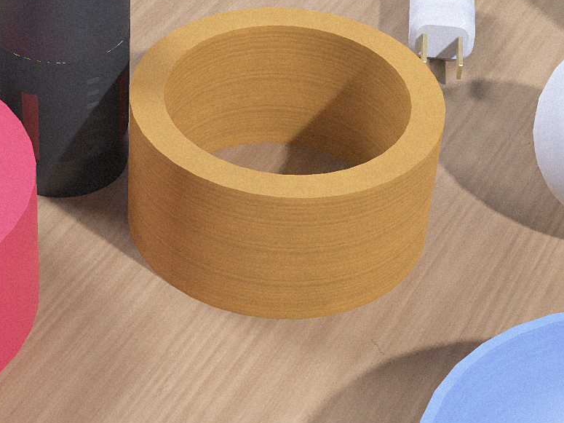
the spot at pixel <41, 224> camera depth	55.7 cm
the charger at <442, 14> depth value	63 cm
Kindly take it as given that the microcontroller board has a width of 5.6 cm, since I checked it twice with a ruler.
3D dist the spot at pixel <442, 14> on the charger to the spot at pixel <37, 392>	21.8 cm
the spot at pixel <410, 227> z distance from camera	53.4 cm
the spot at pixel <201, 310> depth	53.2 cm
